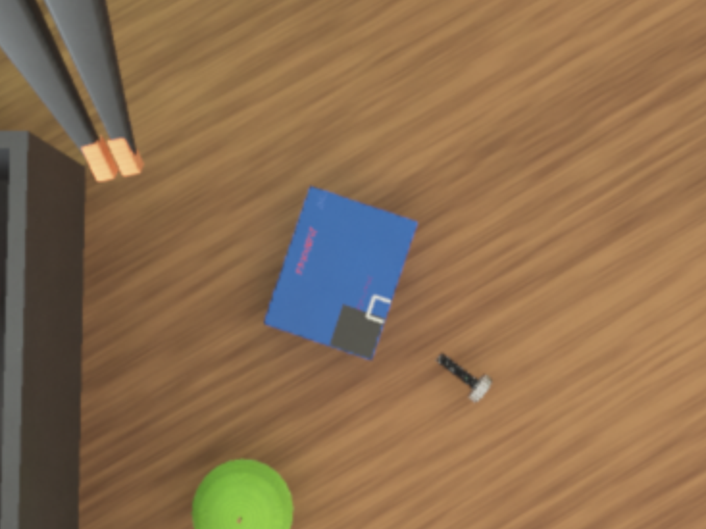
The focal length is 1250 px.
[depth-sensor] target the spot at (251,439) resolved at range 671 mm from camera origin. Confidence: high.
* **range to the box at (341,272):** 652 mm
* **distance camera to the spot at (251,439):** 671 mm
